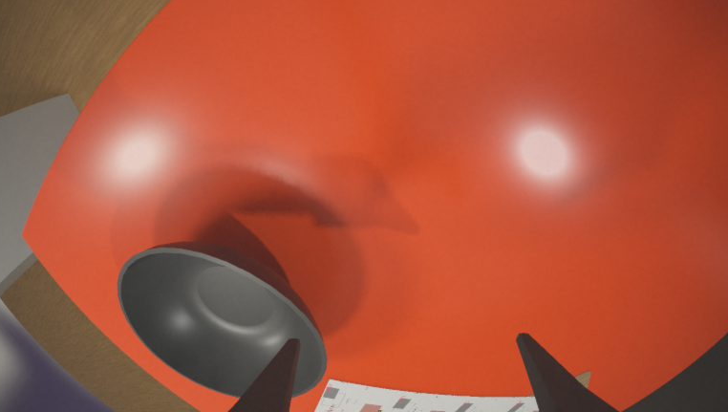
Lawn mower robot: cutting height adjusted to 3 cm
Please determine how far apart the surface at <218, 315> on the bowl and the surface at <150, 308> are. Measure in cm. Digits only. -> 5.2
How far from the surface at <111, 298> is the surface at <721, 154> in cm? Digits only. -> 54.8
